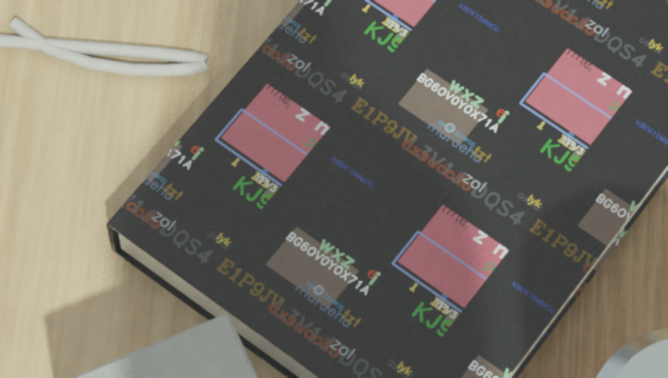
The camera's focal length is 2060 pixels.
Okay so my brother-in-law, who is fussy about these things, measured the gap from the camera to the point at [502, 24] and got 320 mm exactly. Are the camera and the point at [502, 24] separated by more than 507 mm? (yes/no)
No.
